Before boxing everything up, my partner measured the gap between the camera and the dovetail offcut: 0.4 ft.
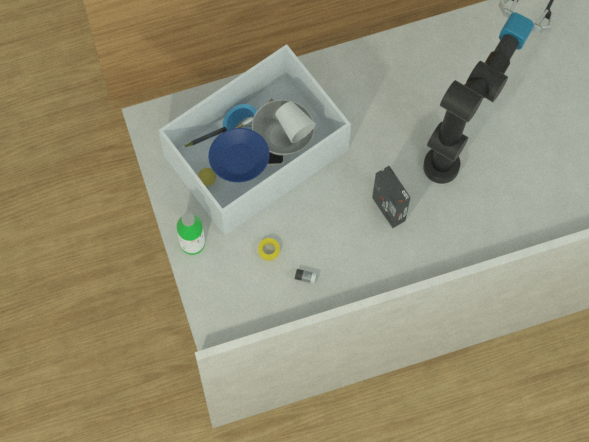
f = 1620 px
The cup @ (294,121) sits 12.7 ft from the camera.
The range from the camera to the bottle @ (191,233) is 12.5 ft.
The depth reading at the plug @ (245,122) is 12.8 ft.
